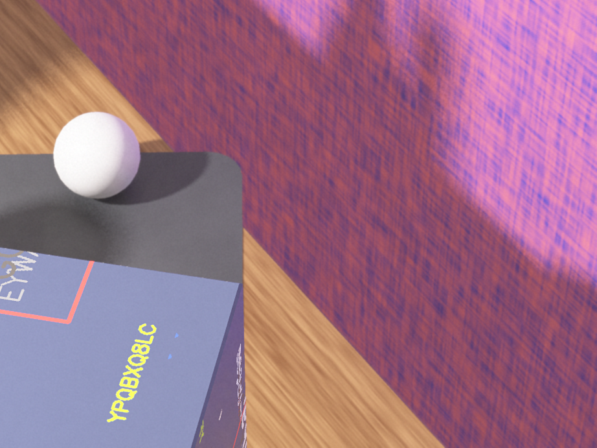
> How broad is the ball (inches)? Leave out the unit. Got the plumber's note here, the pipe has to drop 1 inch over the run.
1.5
